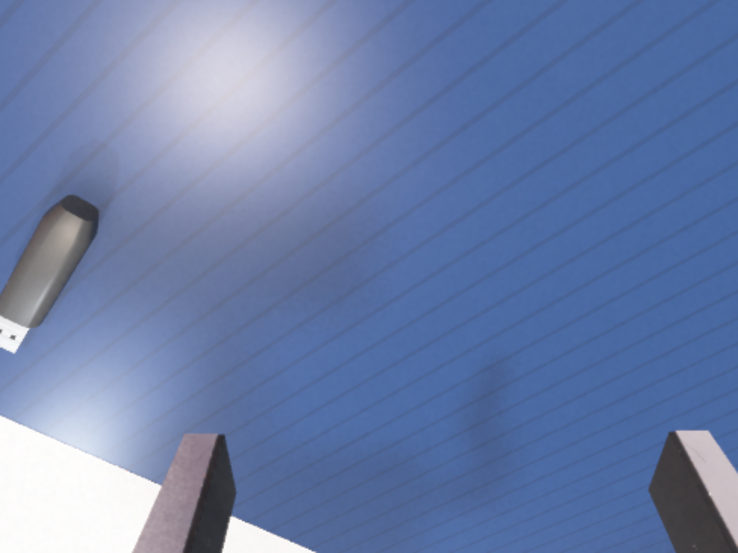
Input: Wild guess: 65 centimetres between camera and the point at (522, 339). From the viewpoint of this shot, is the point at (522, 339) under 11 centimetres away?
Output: No.
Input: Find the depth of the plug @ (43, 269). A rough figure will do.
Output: 15 centimetres.
